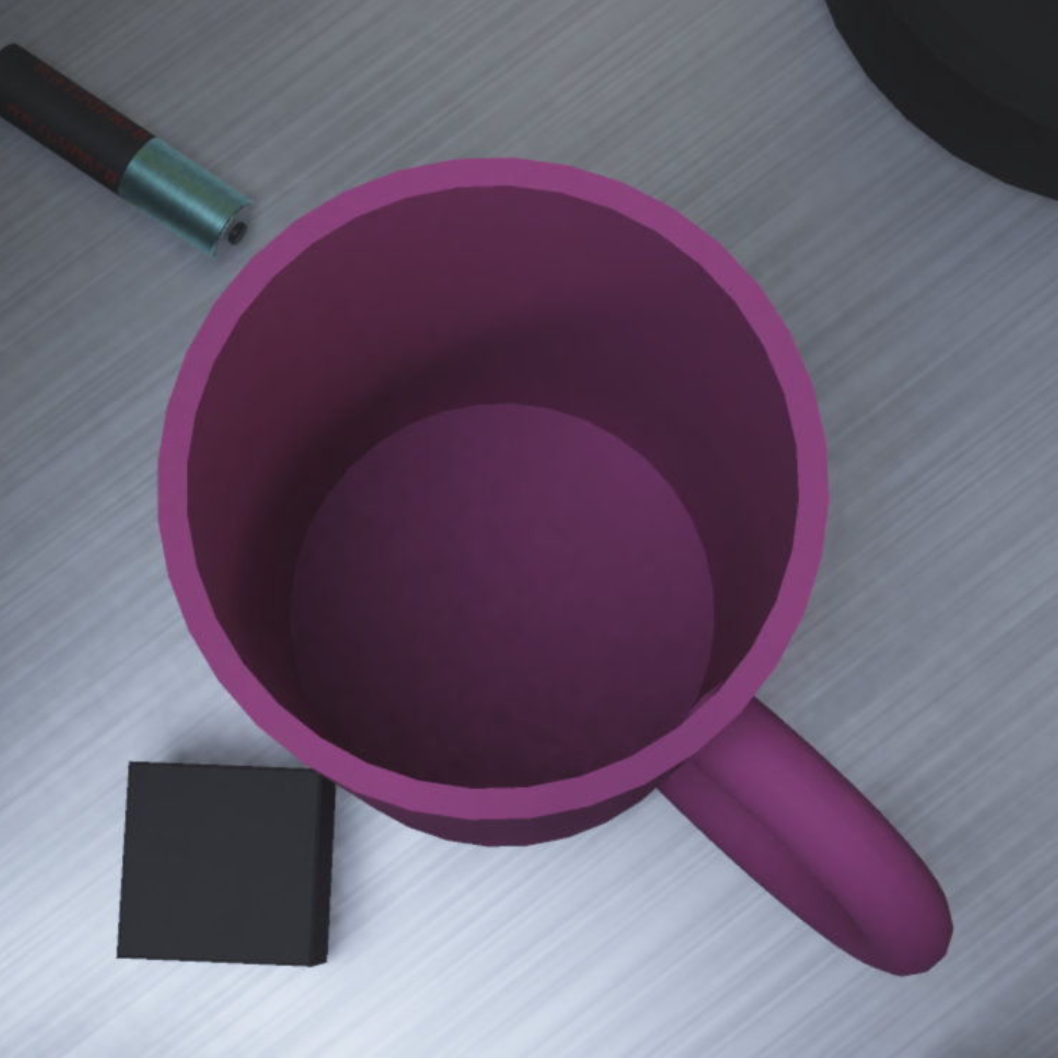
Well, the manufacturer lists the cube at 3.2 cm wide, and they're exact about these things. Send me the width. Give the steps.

Actual size: about 3.2 cm (from the question)
So the width is 3.2 cm.
